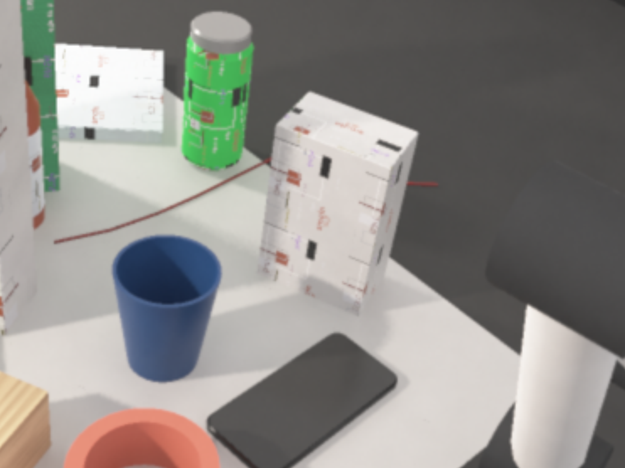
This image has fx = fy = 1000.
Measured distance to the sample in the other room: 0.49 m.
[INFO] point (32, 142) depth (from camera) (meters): 0.846
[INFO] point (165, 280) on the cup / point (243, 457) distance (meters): 0.156
